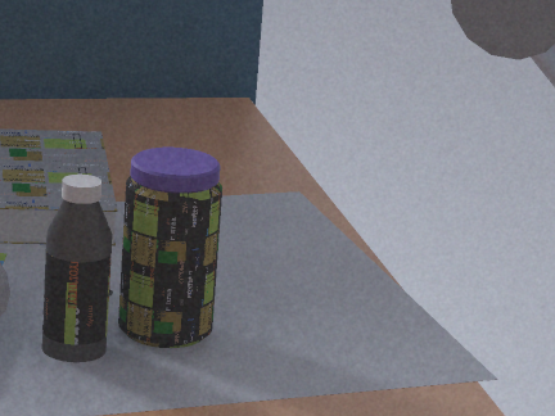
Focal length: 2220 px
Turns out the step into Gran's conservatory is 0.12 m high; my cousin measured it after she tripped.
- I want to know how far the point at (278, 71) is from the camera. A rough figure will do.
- 5.1 m
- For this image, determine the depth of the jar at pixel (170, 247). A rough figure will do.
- 1.7 m
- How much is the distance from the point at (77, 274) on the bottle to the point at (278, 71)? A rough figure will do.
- 3.4 m
